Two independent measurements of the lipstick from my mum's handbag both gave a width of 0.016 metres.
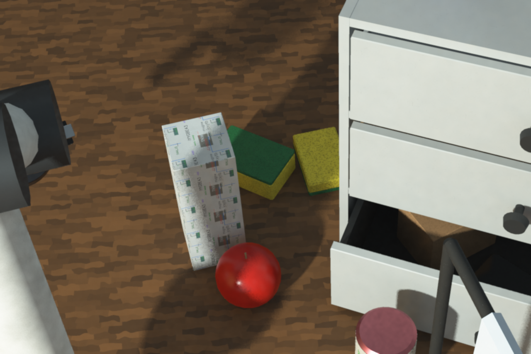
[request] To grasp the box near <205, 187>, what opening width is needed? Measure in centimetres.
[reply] It's about 7.4 centimetres across.
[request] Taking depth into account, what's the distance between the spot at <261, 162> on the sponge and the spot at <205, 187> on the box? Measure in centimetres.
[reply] I get 19.2 centimetres.
